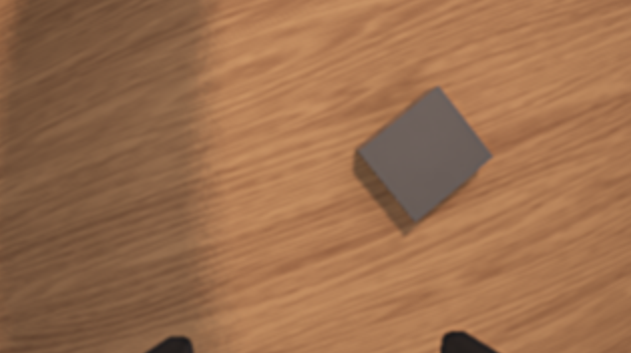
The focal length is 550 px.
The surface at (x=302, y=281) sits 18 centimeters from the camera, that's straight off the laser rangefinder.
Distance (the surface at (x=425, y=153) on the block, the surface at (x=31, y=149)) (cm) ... 13.4
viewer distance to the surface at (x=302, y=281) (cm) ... 18
